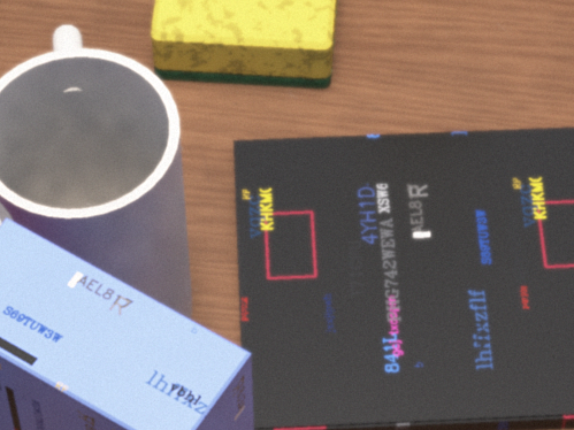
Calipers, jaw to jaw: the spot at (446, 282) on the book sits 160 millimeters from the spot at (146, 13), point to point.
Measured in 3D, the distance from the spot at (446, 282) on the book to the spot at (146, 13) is 160 millimeters.
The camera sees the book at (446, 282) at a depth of 763 millimeters.
